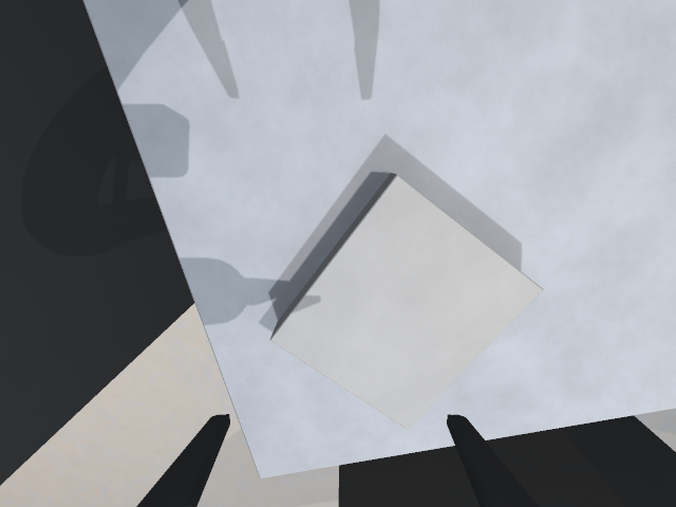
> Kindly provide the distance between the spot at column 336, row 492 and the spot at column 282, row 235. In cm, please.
148.3 centimeters
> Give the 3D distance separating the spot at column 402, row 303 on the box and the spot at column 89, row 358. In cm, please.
59.3 centimeters or so.
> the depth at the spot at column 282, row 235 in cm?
Estimated at 25.5 centimeters.
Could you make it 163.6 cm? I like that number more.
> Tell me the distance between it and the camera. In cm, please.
Around 25.5 centimeters.
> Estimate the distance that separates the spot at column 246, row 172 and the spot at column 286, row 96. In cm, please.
I get 6 centimeters.
